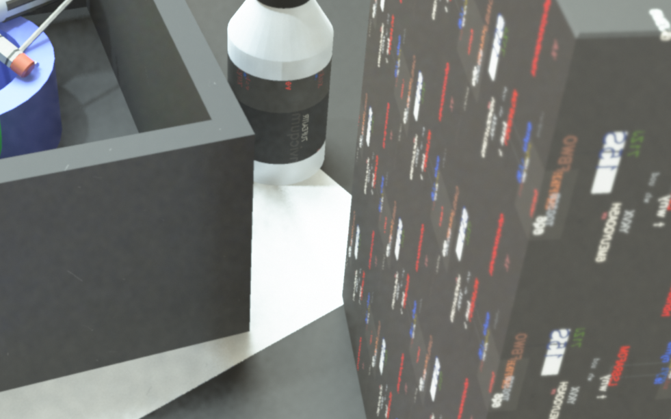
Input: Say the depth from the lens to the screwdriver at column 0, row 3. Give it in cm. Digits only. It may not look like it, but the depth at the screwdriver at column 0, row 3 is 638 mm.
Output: 63.8
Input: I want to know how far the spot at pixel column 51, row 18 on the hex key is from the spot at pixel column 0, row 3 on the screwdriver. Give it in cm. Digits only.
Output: 2.8
